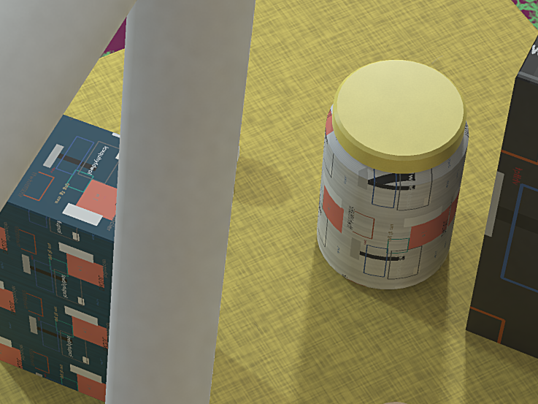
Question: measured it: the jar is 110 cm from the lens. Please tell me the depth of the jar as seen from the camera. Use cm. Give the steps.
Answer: Depth = 110.0 cm (your figure)
There's nothing to calculate: the depth is 110.0 cm.
